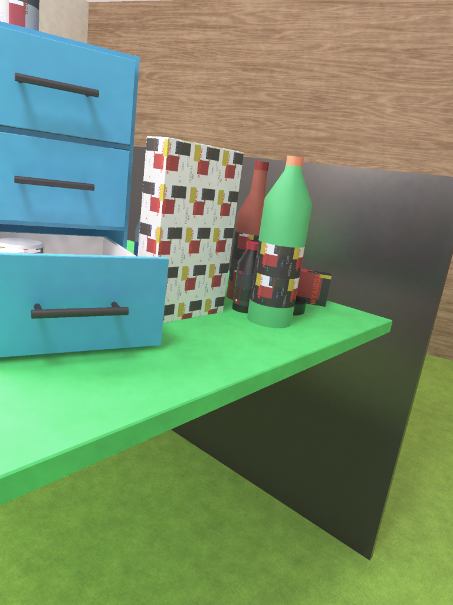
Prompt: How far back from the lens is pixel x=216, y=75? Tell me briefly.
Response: The depth is 380 cm.

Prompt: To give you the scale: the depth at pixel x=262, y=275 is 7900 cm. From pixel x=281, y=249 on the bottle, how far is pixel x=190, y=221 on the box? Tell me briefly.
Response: My estimate is 17 cm.

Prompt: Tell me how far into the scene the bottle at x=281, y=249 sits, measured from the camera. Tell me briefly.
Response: It's 81 cm away.

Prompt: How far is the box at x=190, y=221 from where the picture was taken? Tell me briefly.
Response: Around 78 cm.

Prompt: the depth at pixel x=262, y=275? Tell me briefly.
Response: Roughly 84 cm. The 7900 cm figure must have the wrong number or unit.

